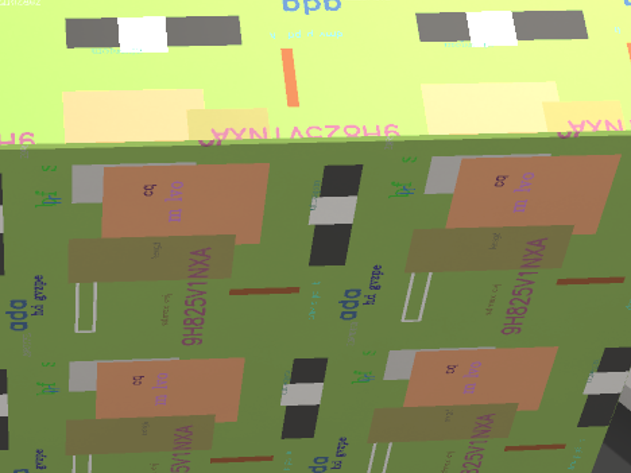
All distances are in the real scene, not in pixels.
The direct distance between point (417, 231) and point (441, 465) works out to 0.11 m.
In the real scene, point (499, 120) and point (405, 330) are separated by 0.08 m, point to point.
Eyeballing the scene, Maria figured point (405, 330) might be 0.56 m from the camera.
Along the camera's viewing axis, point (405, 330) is 0.59 m out.
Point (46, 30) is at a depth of 0.53 m.
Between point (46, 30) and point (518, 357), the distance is 0.15 m.
